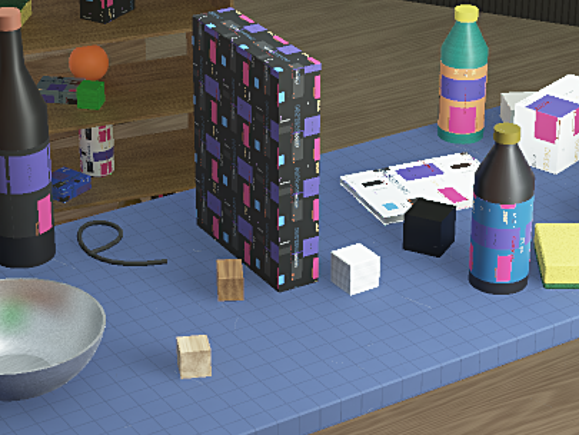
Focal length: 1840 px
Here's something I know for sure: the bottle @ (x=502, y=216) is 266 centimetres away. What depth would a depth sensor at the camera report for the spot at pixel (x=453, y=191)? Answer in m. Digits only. 3
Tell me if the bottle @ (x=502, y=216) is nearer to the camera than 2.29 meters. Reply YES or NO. NO
